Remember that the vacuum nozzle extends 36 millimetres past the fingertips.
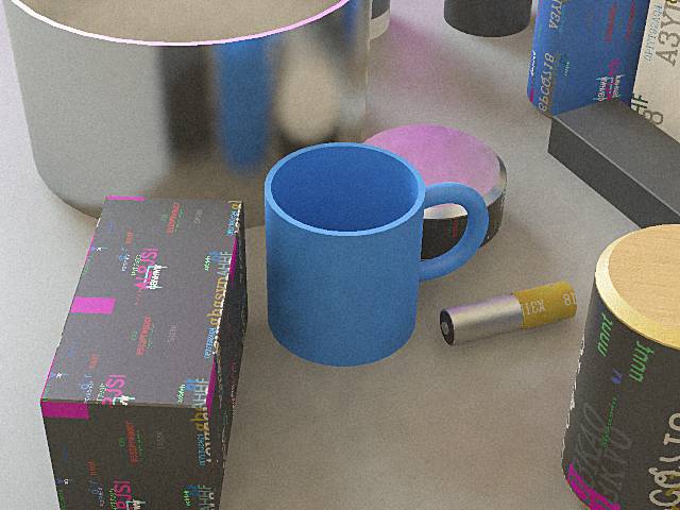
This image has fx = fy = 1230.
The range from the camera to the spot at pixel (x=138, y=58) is 588 millimetres.
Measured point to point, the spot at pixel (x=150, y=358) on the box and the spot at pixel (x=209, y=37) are 366 millimetres apart.
